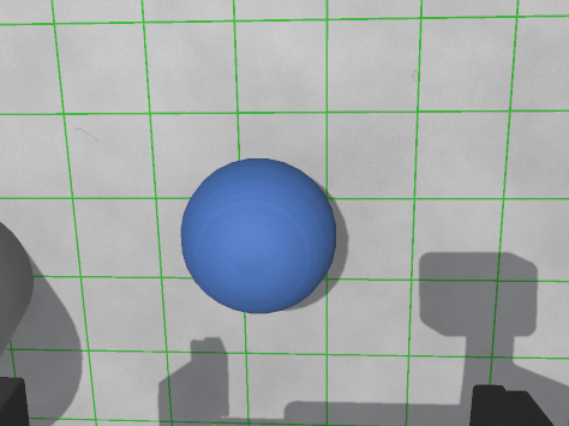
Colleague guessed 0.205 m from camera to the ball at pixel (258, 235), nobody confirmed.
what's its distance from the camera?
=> 0.216 m
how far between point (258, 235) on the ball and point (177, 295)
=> 0.083 m
